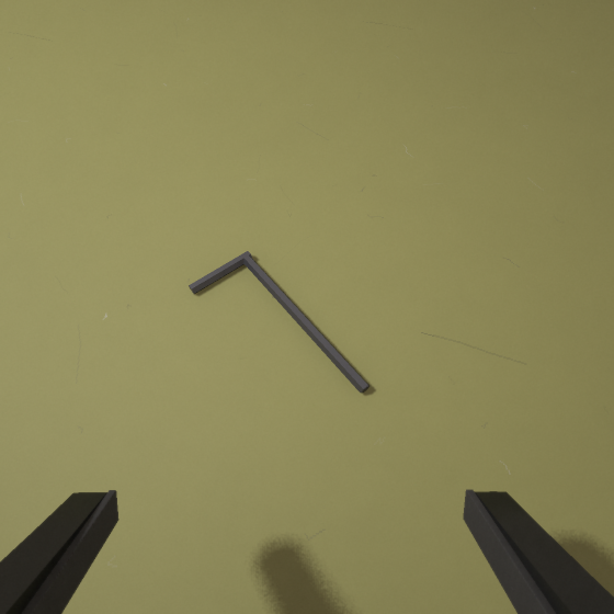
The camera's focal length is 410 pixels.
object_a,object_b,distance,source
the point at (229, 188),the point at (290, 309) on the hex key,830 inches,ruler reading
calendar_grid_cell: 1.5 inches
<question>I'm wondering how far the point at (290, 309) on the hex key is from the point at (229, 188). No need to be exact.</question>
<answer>That 830 inches doesn't fit this picture. I'd estimate 3 inches.</answer>
